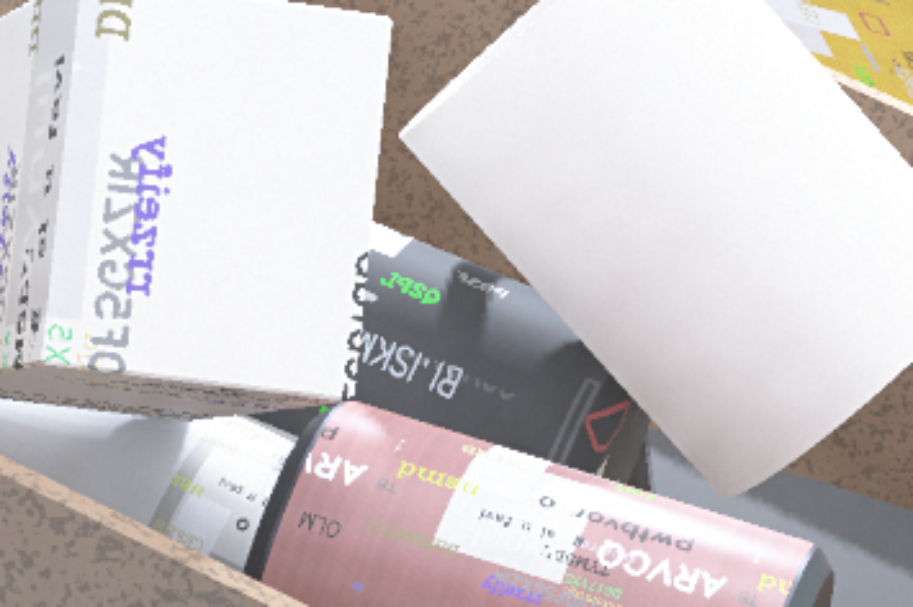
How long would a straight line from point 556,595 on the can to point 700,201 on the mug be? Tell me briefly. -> About 12.4cm apart.
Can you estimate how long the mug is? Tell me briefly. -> About 11.1cm, I think.
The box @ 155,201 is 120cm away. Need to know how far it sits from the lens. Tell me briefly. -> That's 120cm.
